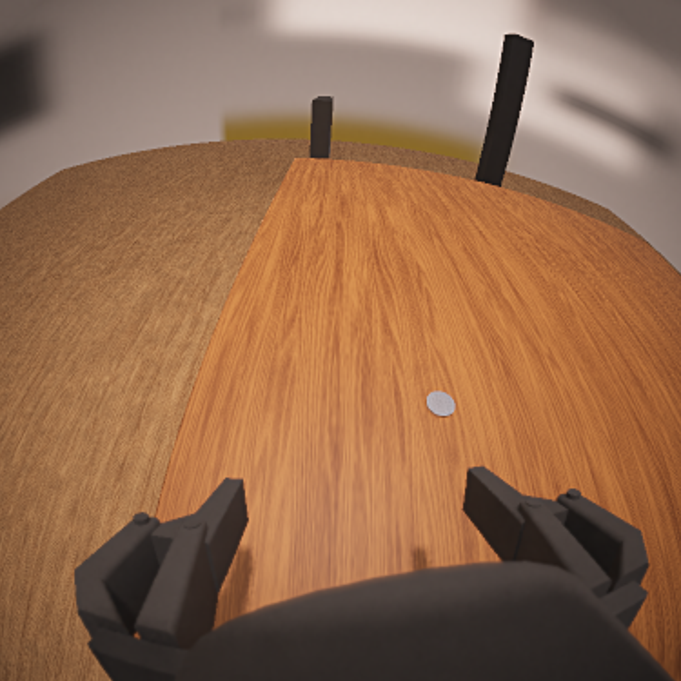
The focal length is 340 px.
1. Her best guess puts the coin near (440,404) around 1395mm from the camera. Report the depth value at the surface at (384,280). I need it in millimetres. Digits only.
315
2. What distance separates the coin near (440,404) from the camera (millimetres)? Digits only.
212
